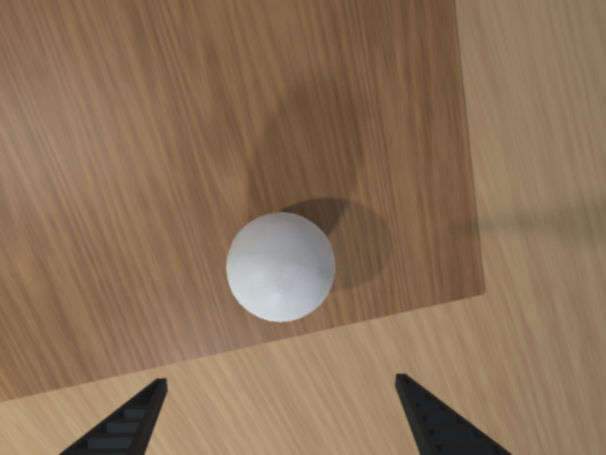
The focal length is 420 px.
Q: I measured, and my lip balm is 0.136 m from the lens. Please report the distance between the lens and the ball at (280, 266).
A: 0.194 m
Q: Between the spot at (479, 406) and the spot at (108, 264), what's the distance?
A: 0.262 m
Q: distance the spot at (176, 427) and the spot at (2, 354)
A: 0.12 m
